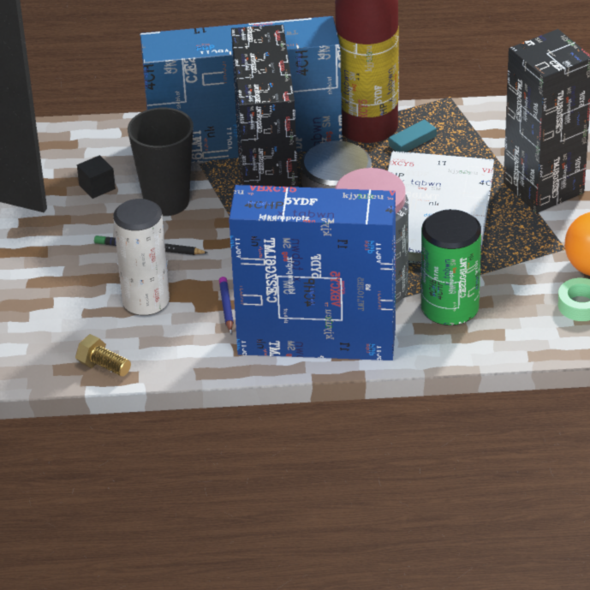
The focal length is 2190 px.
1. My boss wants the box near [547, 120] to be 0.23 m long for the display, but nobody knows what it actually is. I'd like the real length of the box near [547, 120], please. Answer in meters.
~0.22 m
